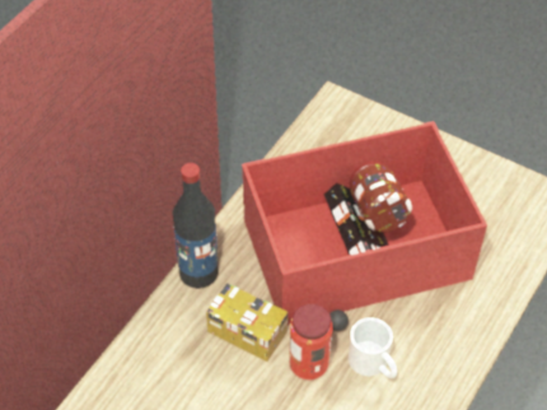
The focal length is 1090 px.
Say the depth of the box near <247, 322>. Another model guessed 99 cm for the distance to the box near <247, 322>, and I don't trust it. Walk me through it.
Physical size ≈ 9.8 cm
Edge pixels: (234, 345), (258, 297)
Size in pixels = √((258 − 234)² + (345 − 297)²) = 54 px
Depth = focal length × physical size ÷ size in pixels = 1090 × 9.8 ÷ 54 = 197.8 cm
